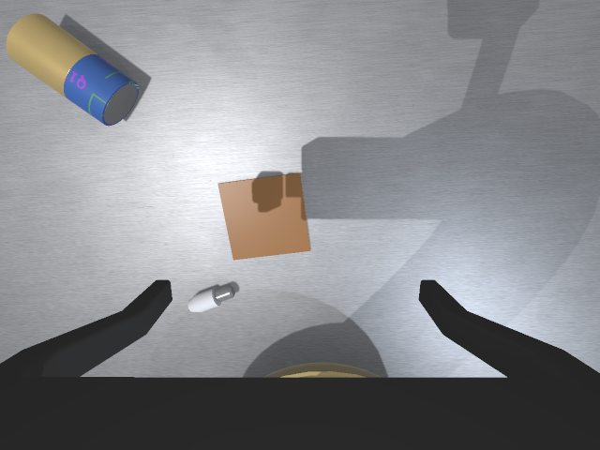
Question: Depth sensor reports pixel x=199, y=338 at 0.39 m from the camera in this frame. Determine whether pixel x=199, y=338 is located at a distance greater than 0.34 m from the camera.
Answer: yes

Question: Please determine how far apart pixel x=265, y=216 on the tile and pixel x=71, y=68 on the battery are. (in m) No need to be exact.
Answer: 0.2 m

